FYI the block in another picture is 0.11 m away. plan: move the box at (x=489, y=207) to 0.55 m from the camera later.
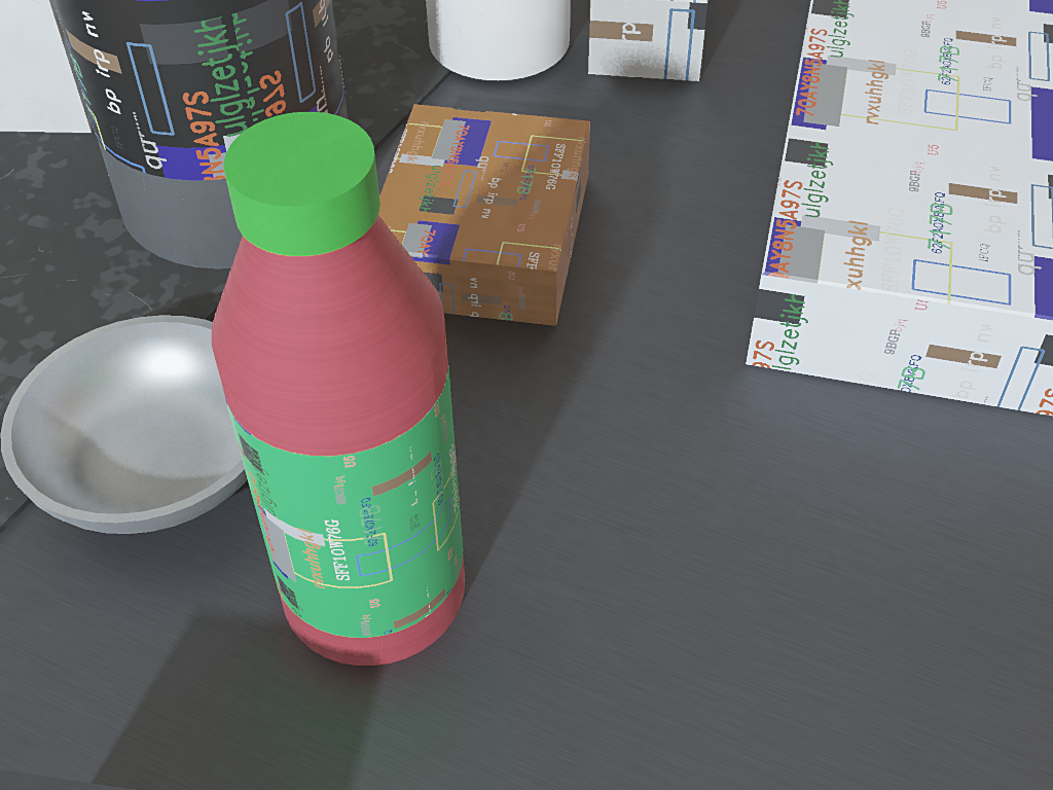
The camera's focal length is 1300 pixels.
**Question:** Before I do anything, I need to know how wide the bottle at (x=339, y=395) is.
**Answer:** Around 0.051 m.

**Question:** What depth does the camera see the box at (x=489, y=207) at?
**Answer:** Around 0.446 m.

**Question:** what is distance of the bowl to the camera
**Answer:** Around 0.409 m.

